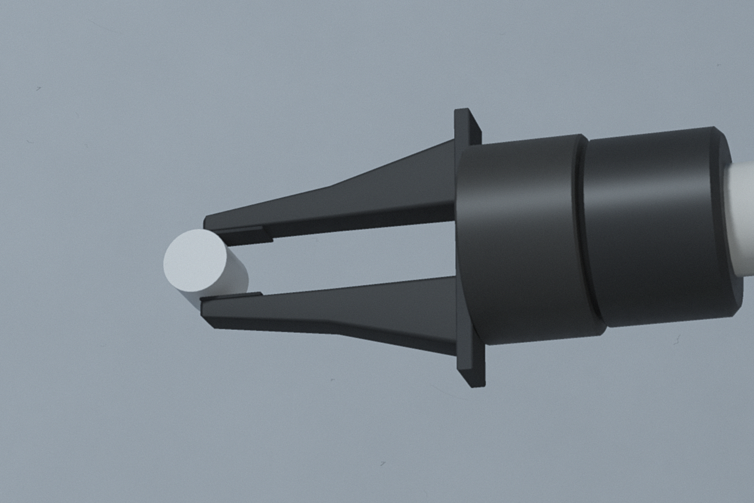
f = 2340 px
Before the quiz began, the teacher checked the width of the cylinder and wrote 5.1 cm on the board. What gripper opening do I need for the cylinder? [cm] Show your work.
Real size = 5.1 cm, as given
No estimate is needed, so the answer is 5.1 cm.
